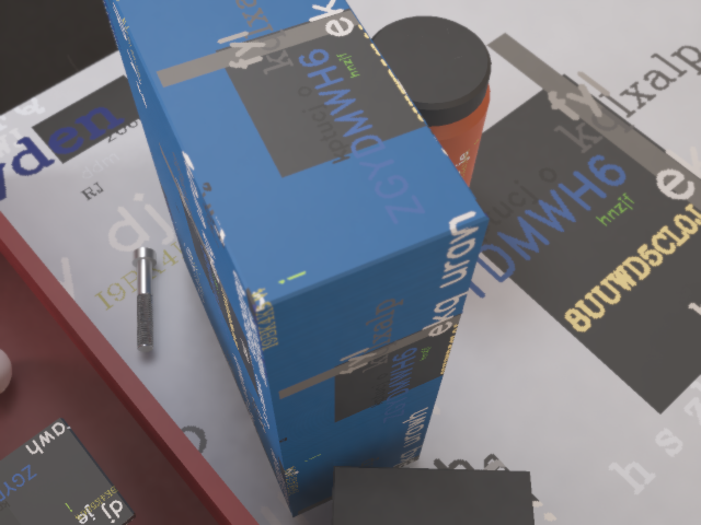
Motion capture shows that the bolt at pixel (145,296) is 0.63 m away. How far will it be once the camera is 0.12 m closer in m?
0.51 m
